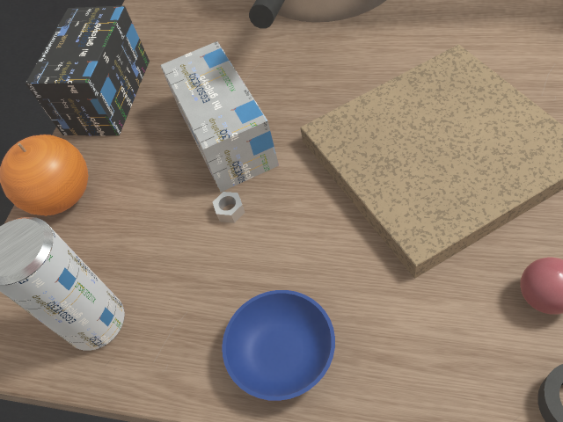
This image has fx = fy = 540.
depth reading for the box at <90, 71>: 543 mm
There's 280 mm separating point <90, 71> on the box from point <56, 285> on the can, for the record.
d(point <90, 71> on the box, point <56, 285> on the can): 280 mm
